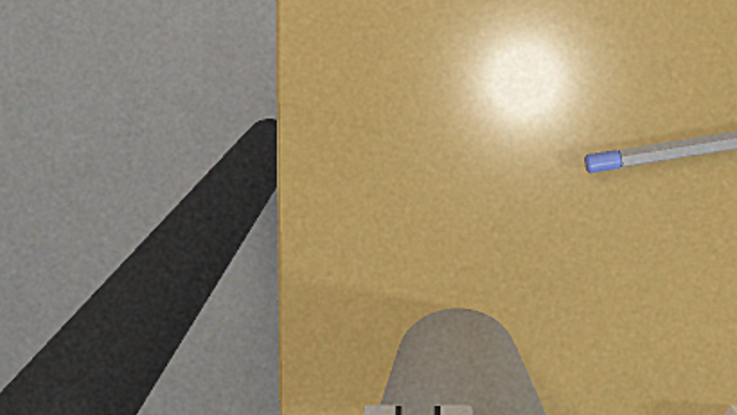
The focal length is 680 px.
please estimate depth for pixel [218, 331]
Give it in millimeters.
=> 1315
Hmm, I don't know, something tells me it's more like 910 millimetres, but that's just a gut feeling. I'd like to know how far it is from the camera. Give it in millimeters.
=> 1315
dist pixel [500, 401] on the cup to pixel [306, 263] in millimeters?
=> 118
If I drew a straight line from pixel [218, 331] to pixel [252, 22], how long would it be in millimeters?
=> 585
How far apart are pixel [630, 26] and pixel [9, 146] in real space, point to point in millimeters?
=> 1182
